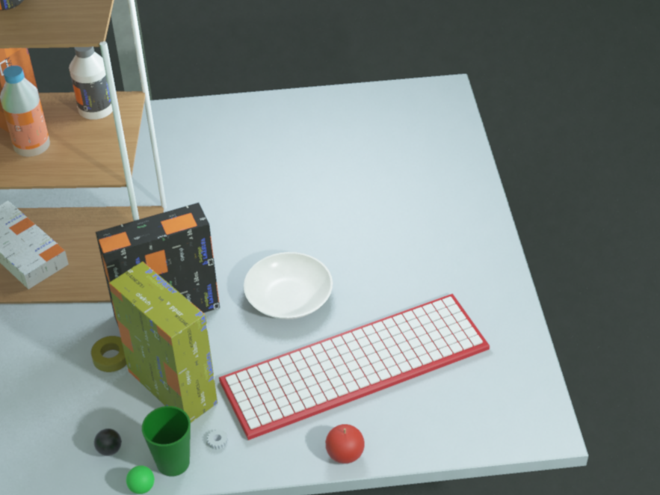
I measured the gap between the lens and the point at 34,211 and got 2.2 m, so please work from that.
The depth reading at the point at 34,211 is 2.2 m.
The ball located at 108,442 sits 1.8 m from the camera.
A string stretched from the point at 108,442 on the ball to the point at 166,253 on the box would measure 0.3 m.
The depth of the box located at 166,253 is 1.9 m.
